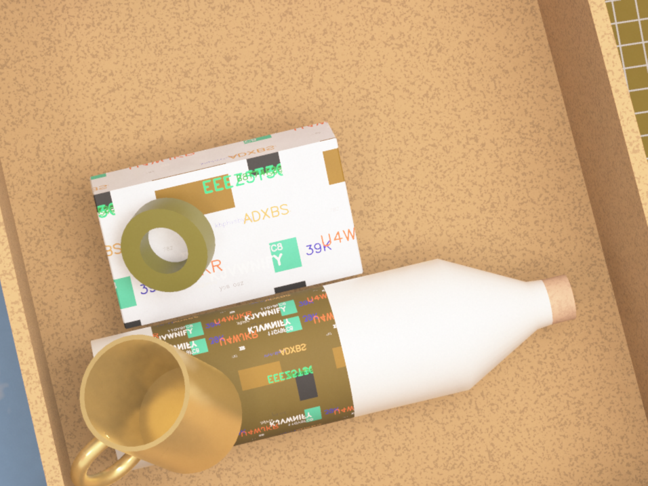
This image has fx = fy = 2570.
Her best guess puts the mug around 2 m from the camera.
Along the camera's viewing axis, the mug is 1.62 m out.
